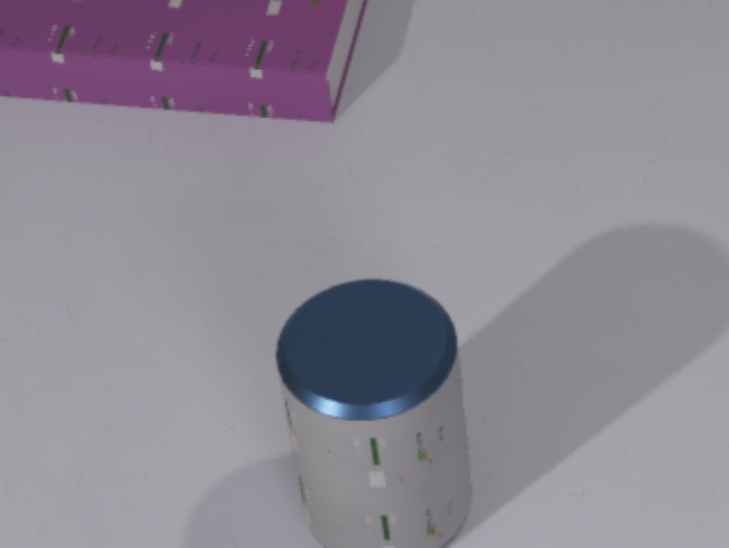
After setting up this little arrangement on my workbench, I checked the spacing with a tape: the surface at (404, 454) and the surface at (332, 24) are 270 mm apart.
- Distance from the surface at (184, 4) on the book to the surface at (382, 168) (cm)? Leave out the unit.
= 11.8
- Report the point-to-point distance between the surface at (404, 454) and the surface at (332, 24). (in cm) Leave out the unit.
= 27
